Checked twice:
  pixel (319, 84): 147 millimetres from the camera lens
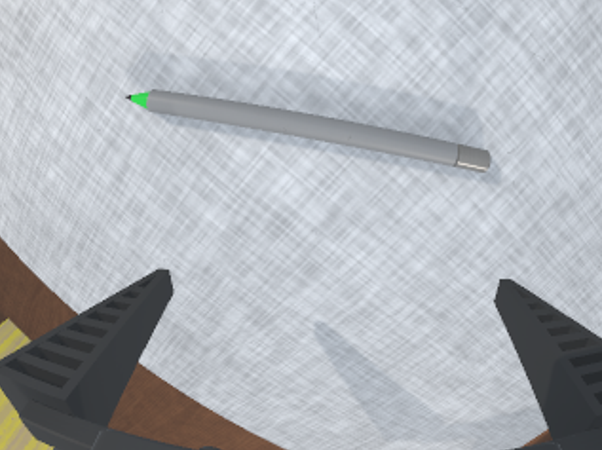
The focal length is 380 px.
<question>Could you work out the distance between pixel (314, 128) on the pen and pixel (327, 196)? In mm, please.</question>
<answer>34 millimetres.</answer>
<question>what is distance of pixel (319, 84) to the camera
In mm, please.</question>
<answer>147 millimetres.</answer>
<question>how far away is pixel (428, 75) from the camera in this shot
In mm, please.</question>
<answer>140 millimetres.</answer>
